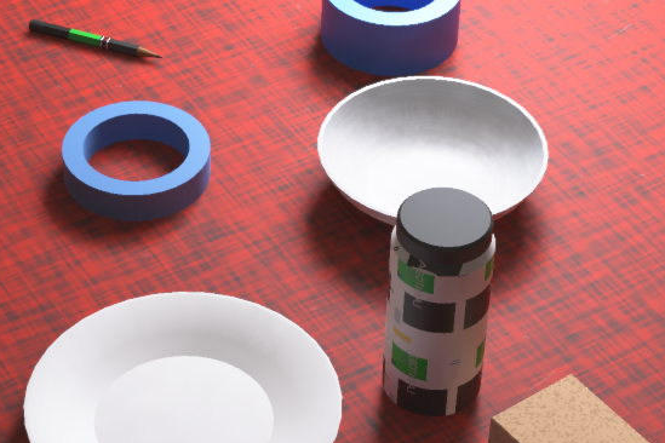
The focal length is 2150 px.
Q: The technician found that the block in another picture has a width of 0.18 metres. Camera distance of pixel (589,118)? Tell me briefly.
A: The camera sees pixel (589,118) at a depth of 1.6 metres.
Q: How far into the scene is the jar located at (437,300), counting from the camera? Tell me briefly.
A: The range from the camera to the jar located at (437,300) is 1.29 metres.
